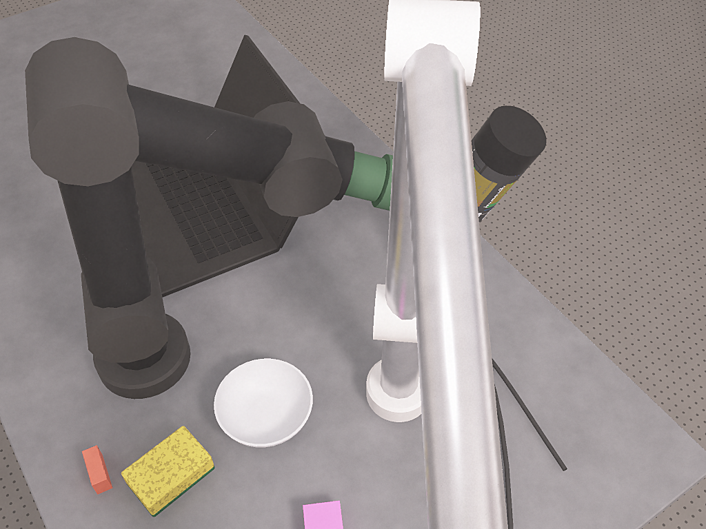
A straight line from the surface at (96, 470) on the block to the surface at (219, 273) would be 354 mm long.
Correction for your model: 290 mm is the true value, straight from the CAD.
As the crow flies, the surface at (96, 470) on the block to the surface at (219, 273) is 290 mm.
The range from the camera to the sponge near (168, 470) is 772 mm.
